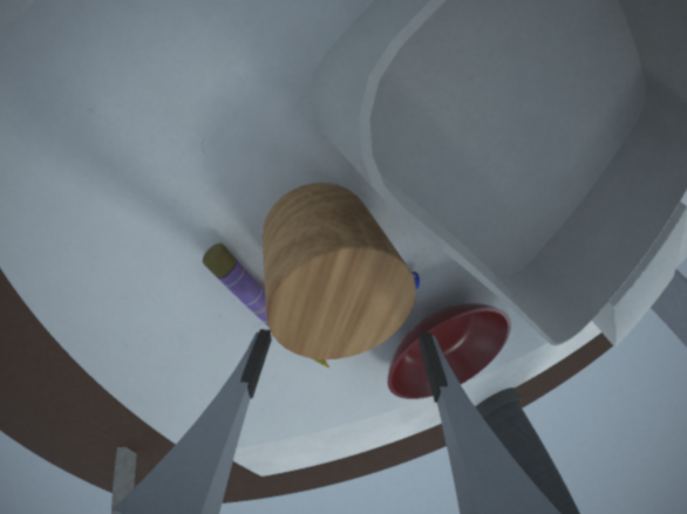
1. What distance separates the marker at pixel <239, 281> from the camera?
143 millimetres
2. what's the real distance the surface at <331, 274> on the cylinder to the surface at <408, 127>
79 millimetres
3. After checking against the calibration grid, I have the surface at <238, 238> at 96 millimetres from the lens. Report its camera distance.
96 millimetres
